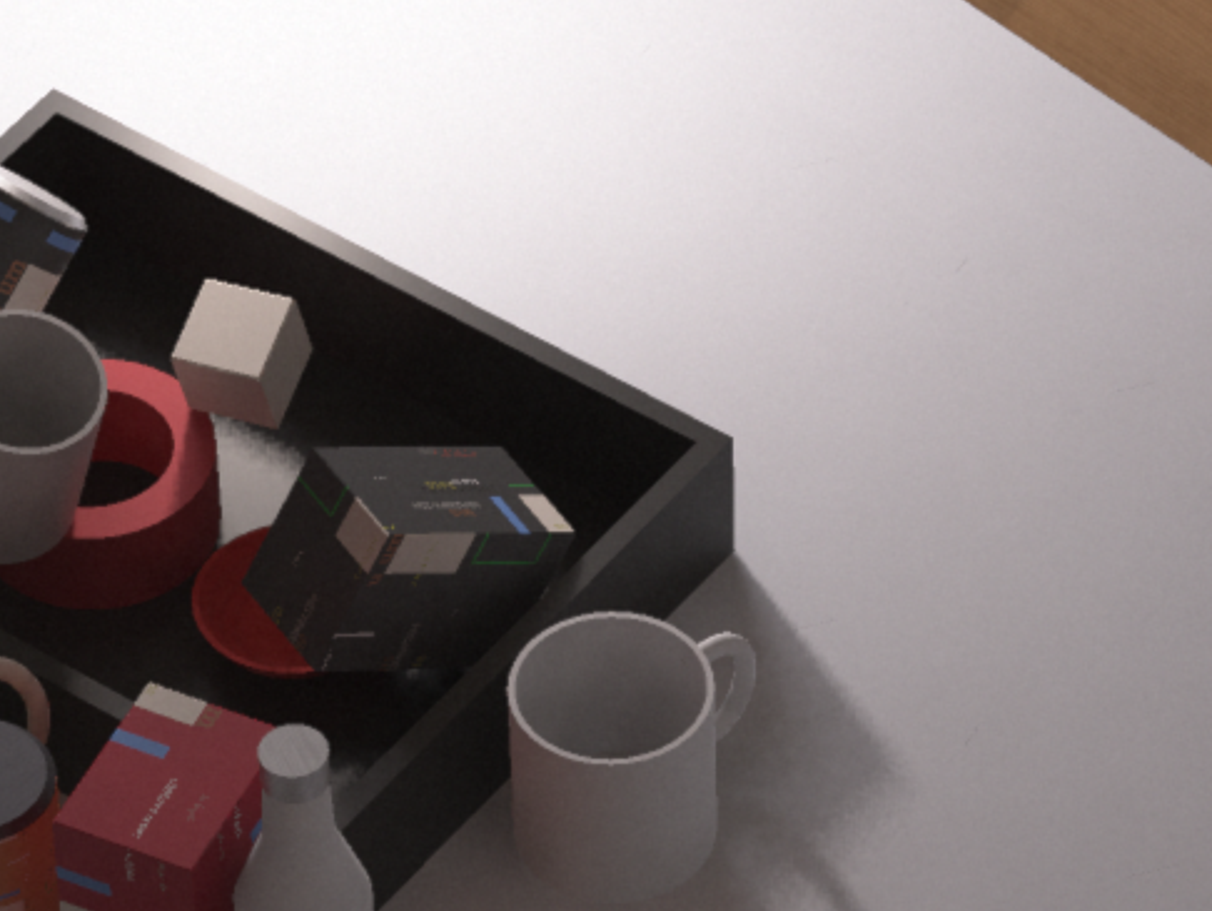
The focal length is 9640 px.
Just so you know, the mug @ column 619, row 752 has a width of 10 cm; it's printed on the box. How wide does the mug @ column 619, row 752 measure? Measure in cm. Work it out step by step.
True size ~ 10.0 cm (from the question)
So the width is 10.0 cm.
